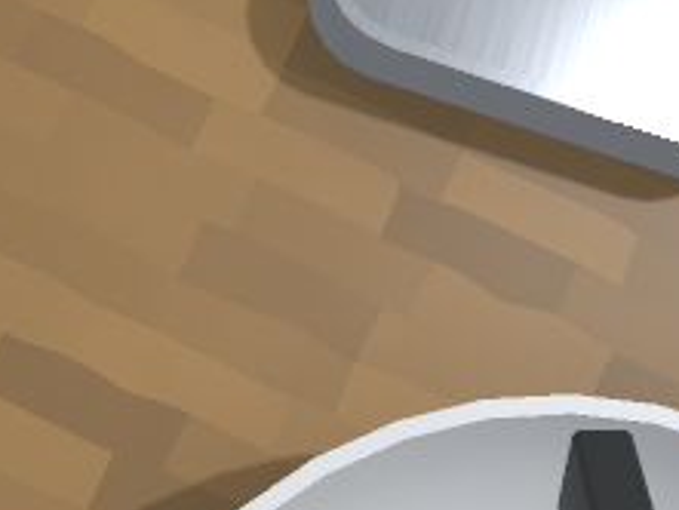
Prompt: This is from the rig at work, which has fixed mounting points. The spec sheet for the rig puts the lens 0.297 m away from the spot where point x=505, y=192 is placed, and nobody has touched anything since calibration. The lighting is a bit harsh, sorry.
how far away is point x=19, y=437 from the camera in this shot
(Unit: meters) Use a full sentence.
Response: Point x=19, y=437 sits 0.275 m from the camera.

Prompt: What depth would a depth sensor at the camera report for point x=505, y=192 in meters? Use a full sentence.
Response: The camera is separated from point x=505, y=192 by 0.297 m.

